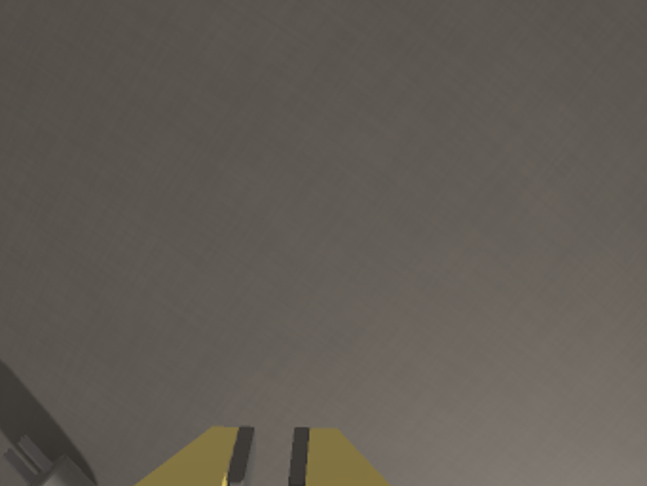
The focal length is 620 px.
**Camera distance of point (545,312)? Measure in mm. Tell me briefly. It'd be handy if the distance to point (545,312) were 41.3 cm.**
Around 212mm.

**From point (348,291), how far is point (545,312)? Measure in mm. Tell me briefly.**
72mm

